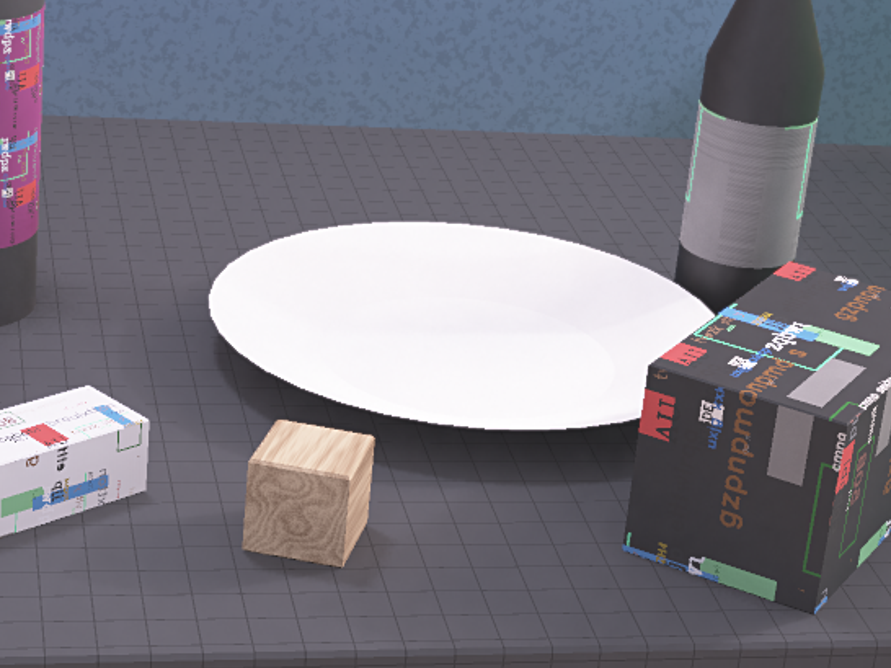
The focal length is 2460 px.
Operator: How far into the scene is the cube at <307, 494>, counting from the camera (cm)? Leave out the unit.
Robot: 97.8
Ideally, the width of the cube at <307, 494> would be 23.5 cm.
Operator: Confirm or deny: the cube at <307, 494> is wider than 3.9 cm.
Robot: yes
